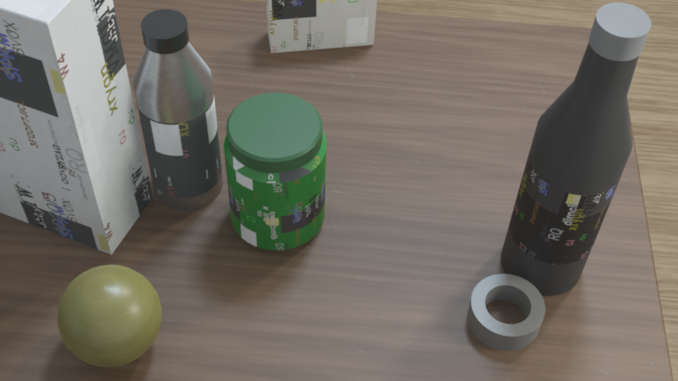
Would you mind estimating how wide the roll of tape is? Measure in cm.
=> About 5 centimeters.
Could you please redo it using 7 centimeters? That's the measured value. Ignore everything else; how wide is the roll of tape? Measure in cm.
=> From what you told me, 7 centimeters.
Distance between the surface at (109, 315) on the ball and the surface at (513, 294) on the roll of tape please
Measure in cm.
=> I get 39 centimeters.
